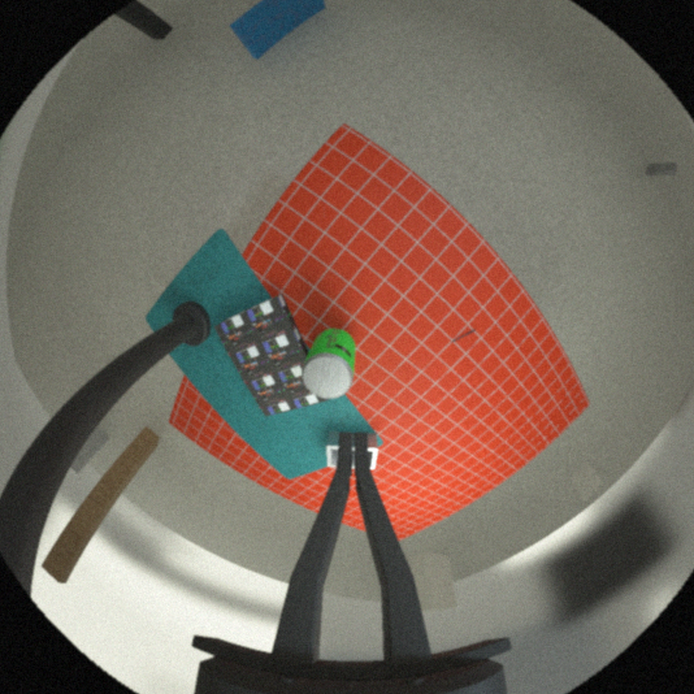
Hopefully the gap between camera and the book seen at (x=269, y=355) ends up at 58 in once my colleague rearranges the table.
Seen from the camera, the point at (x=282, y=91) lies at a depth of 27.6 in.
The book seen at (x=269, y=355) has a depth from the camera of 17.3 in.
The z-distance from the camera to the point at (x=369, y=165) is 12.8 in.
